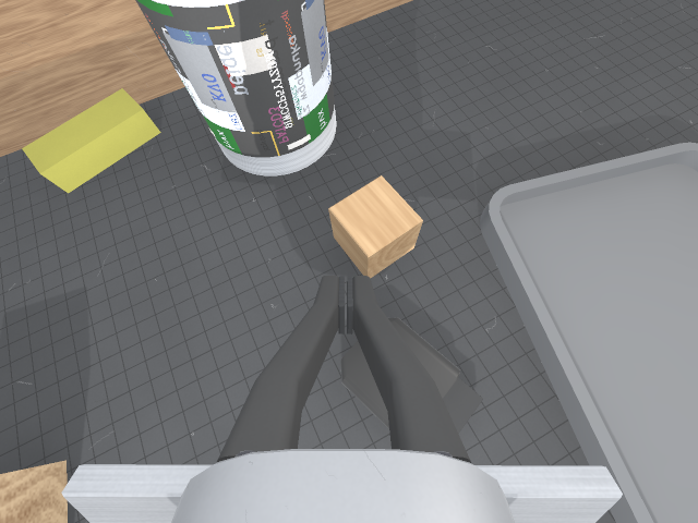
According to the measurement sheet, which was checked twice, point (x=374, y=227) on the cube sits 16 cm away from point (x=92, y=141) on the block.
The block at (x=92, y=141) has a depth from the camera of 17.5 cm.
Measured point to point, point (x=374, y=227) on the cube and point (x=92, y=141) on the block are 16 cm apart.
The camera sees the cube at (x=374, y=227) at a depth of 13.6 cm.
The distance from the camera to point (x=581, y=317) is 14.3 cm.
